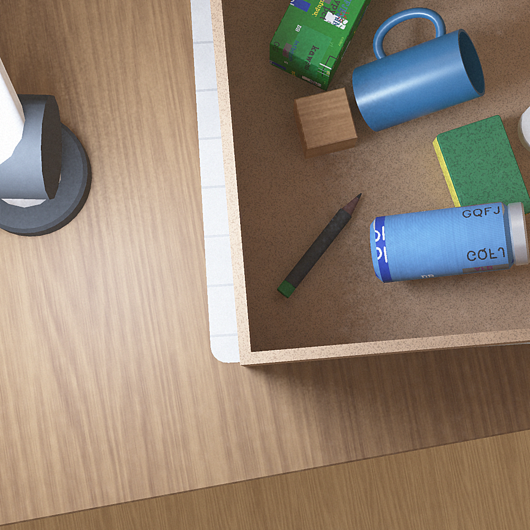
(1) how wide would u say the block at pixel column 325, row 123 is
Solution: 5.5 cm
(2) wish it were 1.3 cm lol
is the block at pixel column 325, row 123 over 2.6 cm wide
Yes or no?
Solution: yes
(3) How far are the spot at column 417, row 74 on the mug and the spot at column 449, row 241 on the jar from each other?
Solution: 16.4 cm
